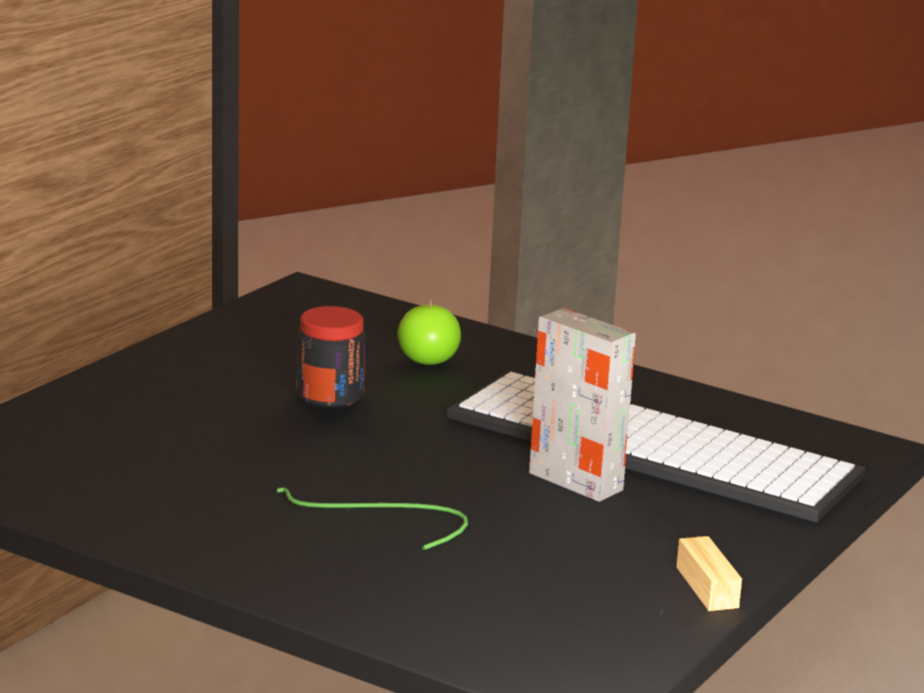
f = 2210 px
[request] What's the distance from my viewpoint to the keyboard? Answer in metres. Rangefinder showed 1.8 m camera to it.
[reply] 1.8 m.
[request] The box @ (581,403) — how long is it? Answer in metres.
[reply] 0.14 m.
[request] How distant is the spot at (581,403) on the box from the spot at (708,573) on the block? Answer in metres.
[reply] 0.2 m.
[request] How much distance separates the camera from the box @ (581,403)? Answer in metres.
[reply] 1.72 m.
